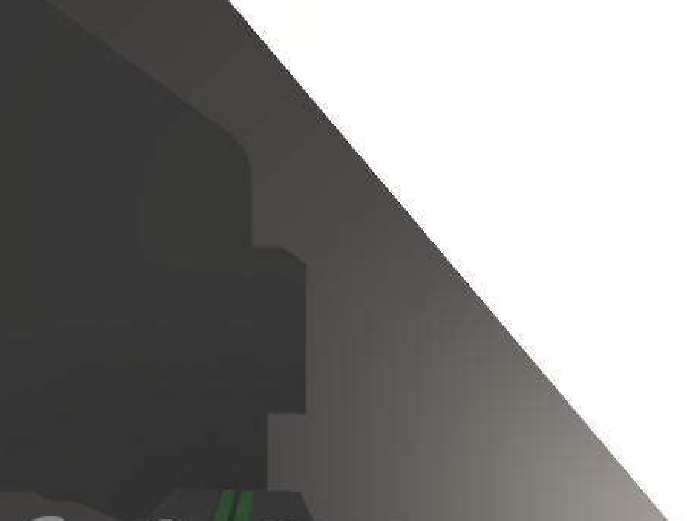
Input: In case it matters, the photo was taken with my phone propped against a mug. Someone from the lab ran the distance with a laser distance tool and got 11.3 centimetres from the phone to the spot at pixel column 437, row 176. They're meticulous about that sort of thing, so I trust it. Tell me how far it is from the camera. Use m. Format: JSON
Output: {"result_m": 0.113}
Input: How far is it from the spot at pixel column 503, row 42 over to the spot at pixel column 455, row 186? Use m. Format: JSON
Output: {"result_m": 0.024}
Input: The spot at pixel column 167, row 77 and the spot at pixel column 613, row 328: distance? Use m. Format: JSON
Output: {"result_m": 0.083}
